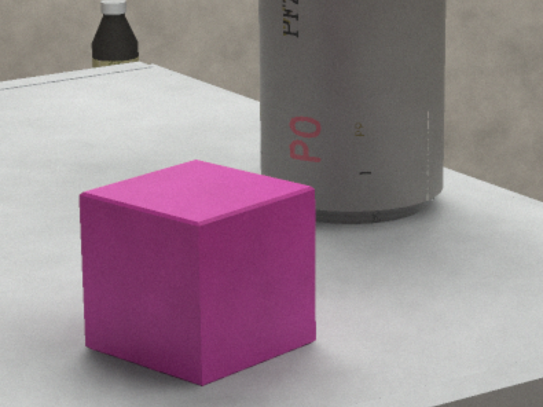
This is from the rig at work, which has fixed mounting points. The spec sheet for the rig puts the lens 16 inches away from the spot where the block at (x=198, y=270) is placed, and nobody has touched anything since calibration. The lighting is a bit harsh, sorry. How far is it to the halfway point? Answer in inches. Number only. 8
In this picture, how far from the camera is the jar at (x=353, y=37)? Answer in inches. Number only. 19.8
